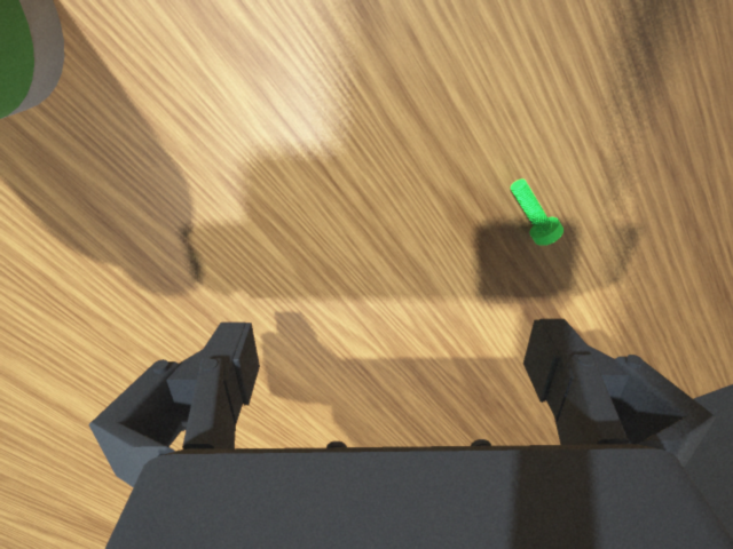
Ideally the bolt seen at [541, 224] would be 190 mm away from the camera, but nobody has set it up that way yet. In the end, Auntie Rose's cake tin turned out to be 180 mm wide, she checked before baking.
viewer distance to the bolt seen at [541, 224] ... 161 mm.
